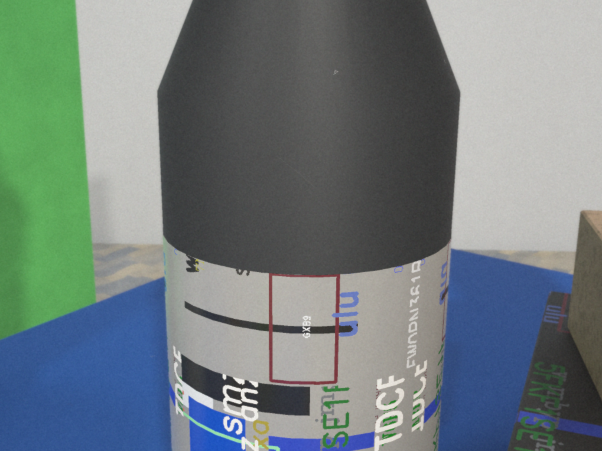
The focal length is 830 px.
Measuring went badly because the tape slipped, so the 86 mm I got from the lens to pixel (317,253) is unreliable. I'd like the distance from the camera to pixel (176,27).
The depth is 2674 mm.

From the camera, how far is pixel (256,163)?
Its depth is about 180 mm.

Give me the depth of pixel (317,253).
Depth: 184 mm.

